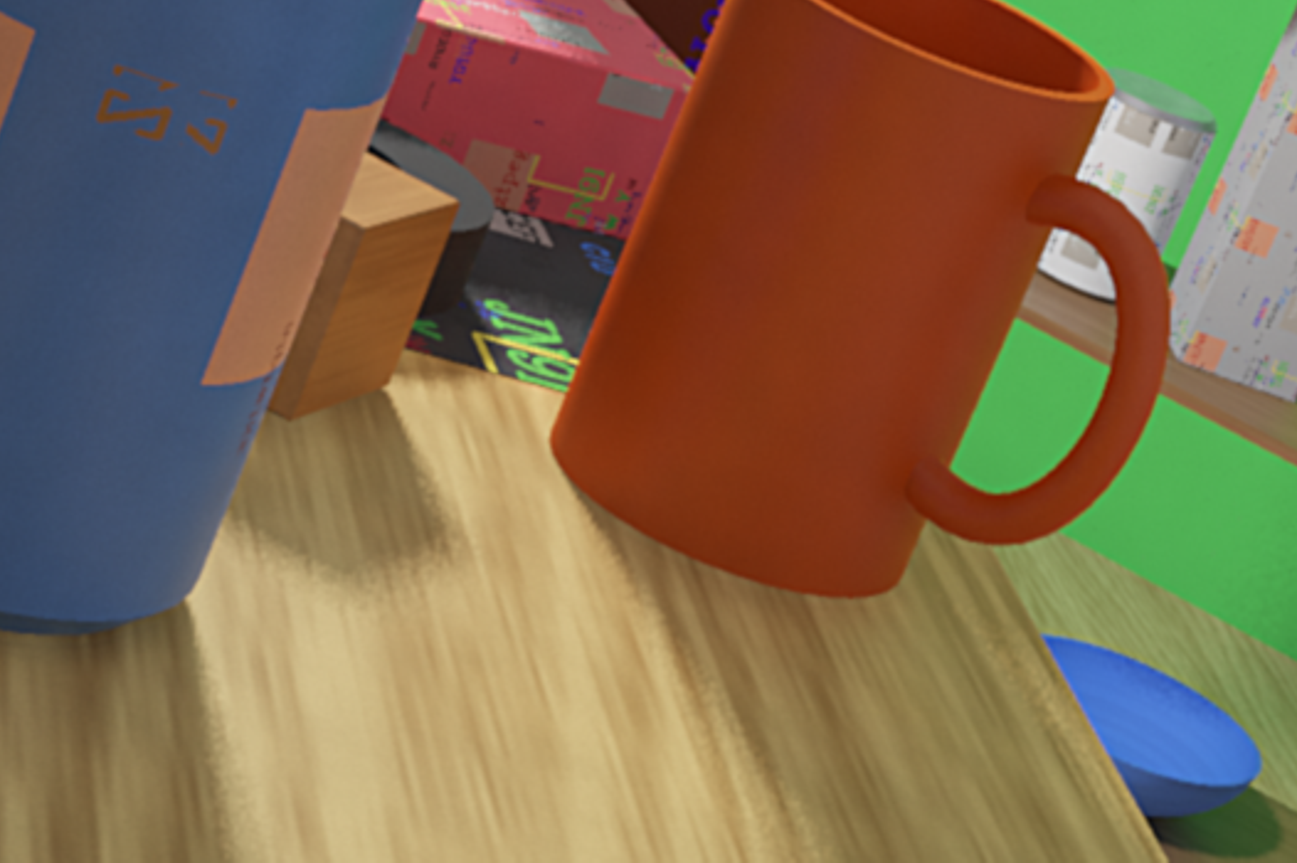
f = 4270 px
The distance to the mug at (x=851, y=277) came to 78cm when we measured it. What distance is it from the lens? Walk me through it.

Depth ≈ 78.0 cm (from the question)
Answer: 78.0 cm
